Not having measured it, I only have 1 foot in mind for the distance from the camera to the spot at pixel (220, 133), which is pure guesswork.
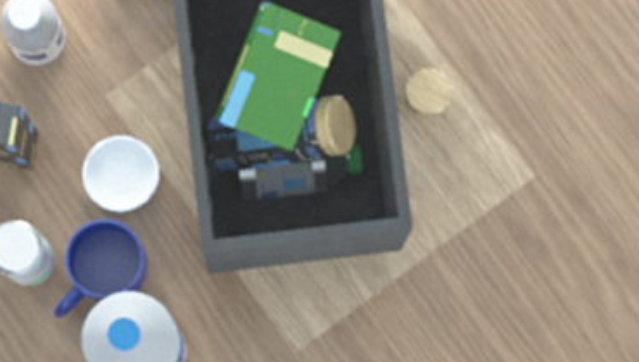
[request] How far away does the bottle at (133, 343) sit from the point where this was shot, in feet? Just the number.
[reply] 7
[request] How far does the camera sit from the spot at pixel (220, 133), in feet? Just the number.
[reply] 7.7
